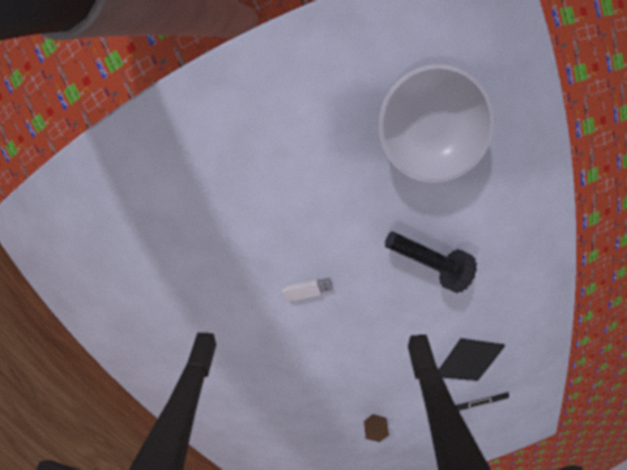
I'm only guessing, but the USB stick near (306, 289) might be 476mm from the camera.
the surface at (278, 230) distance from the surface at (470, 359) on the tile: 282mm.
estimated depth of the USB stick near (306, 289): 342mm.
